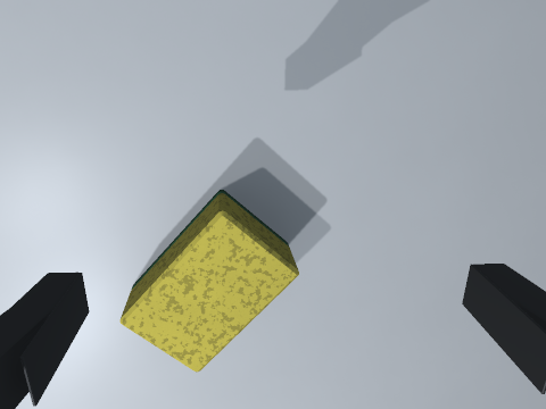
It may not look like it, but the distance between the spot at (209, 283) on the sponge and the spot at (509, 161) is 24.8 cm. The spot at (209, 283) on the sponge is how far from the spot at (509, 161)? 24.8 cm, as you mentioned.
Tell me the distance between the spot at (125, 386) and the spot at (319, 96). I get 30 cm.
